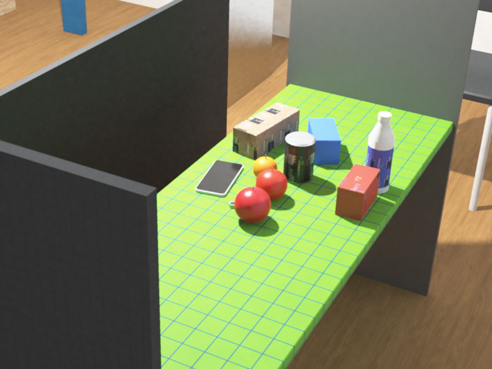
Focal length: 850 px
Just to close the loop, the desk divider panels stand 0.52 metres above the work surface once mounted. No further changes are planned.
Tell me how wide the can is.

0.07 metres

